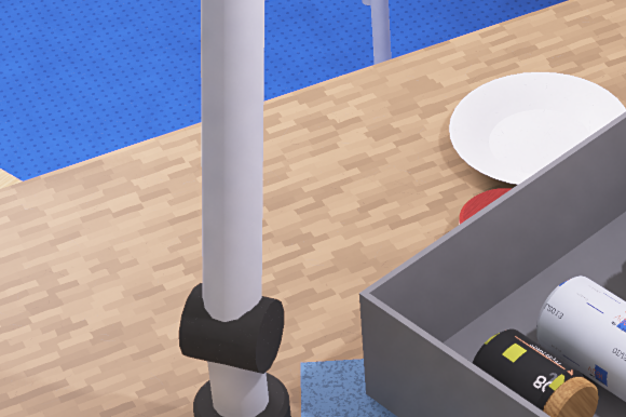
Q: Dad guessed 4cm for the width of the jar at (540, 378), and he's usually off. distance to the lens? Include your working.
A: Real size ≈ 4.6 cm
Edge pixels: (525, 399), (555, 355)
Size in pixels = √((555 - 525)² + (399 - 355)²) = 53 px
Focal length ≈ 2160 px
Distance = focal length · real size / size in pixels = 2160 · 4.6 / 53 = 187.5 cm
